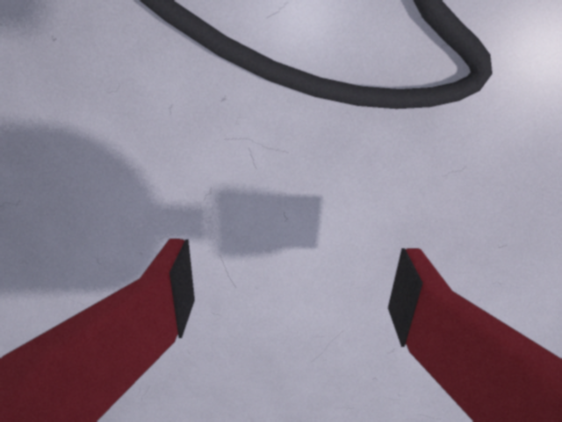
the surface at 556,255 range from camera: 14.6 cm.
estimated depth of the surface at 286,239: 14.5 cm.
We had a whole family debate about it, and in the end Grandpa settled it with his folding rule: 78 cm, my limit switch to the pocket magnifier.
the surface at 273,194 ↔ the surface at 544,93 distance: 9.8 cm.
